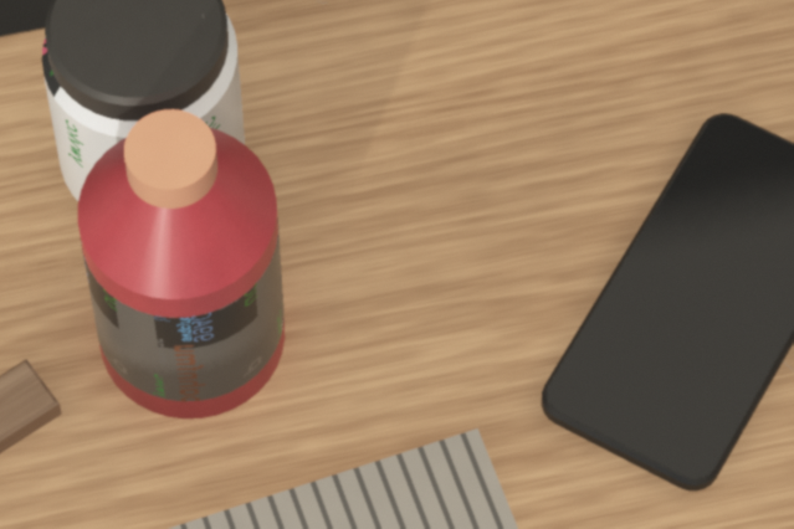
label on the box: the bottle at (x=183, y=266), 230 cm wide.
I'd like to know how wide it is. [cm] Roughly 6.5 cm. The 230 cm figure must have the wrong number or unit.
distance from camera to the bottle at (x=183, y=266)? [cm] I'd say 107.3 cm.
